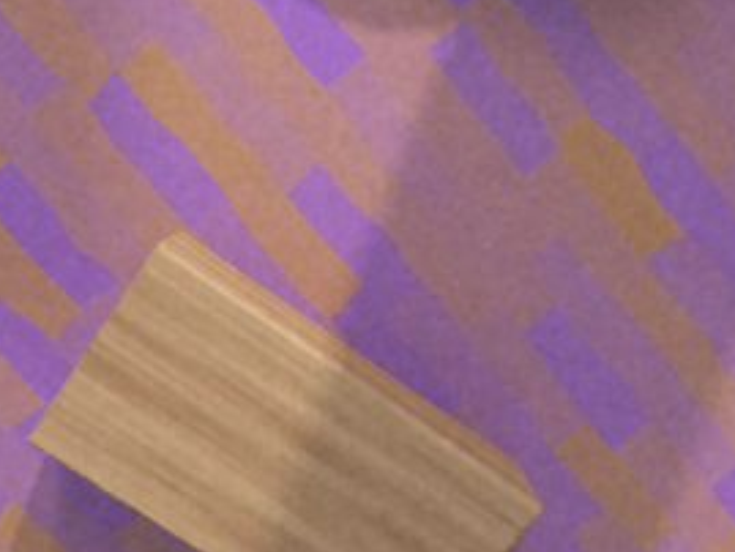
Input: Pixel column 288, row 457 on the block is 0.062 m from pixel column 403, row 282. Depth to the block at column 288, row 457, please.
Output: 0.23 m
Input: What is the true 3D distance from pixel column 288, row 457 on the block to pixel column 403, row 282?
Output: 0.062 m
